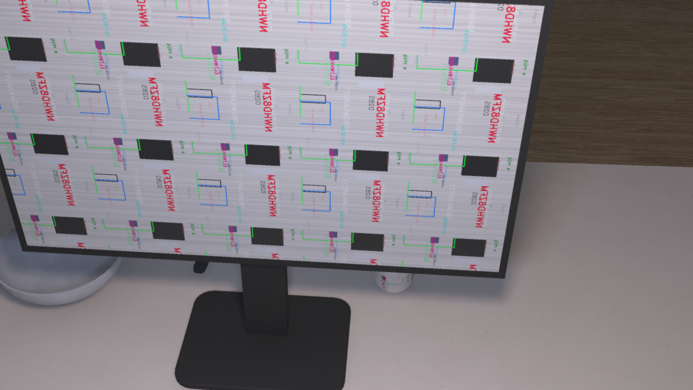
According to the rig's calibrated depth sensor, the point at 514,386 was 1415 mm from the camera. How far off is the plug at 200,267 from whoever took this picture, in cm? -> 161.4 centimetres
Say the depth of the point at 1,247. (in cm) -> 156.9 centimetres
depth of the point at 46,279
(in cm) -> 158.9 centimetres
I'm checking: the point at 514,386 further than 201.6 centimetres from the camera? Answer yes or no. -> no
